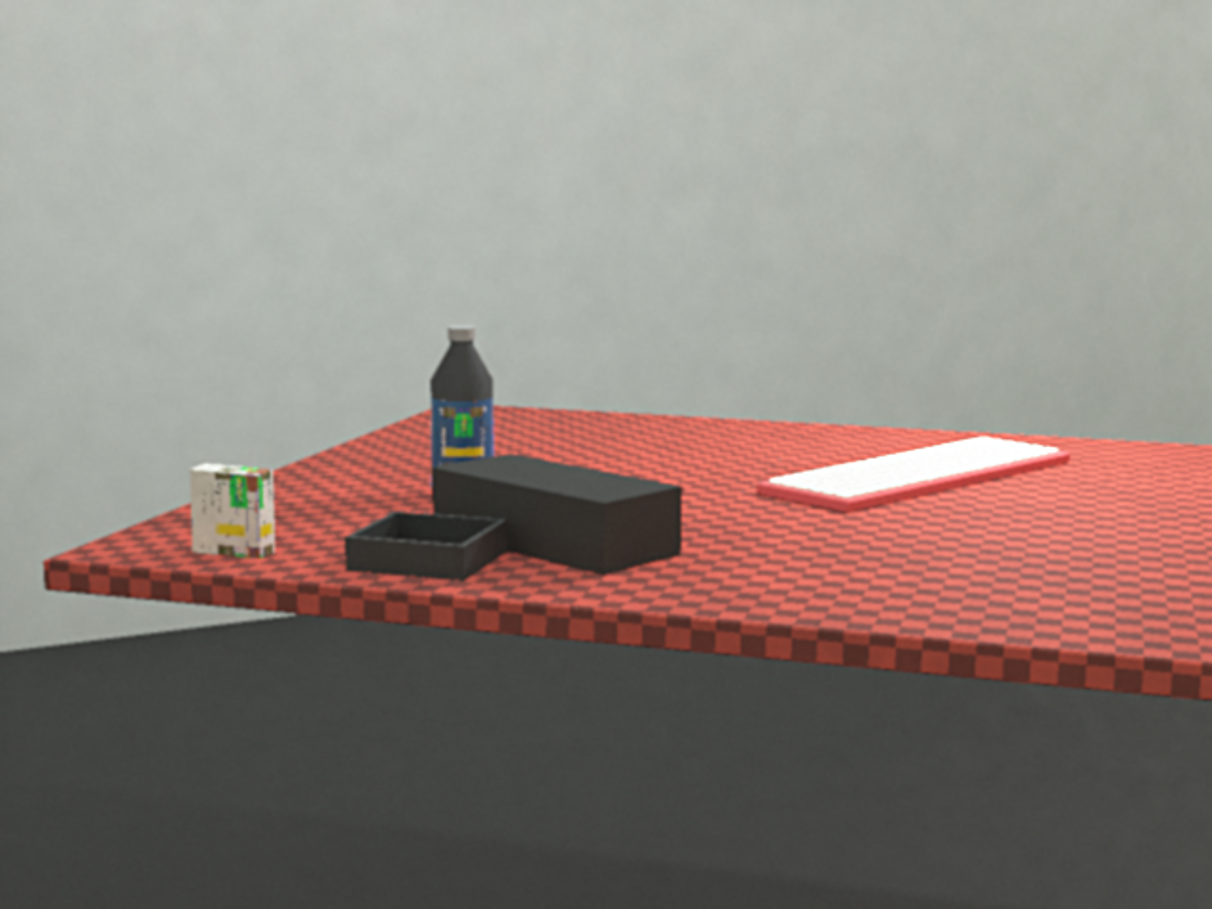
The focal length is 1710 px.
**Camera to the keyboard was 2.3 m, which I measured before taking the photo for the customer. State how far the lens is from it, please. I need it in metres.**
2.3 m

